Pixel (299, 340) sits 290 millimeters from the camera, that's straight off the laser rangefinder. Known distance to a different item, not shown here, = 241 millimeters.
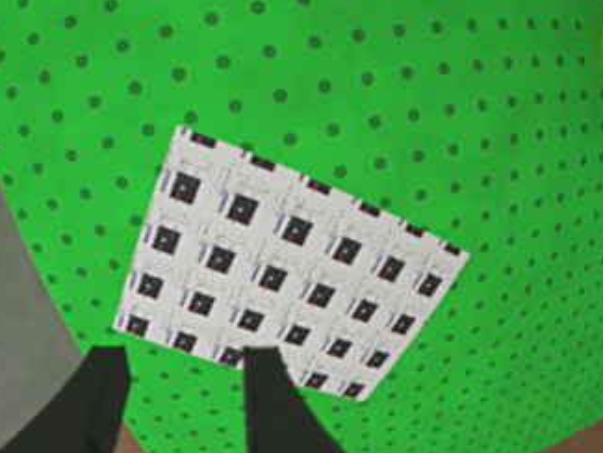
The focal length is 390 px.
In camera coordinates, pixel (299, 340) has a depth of 290 millimeters.
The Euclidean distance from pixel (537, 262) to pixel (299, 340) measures 215 millimeters.
